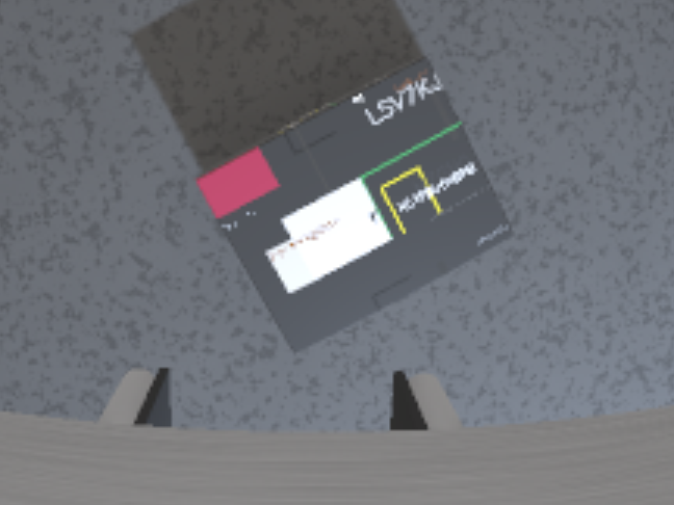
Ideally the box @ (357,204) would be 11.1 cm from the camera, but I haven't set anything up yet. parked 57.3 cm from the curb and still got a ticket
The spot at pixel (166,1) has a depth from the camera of 34.6 cm.
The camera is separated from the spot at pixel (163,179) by 36.8 cm.
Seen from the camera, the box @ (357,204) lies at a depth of 32.8 cm.
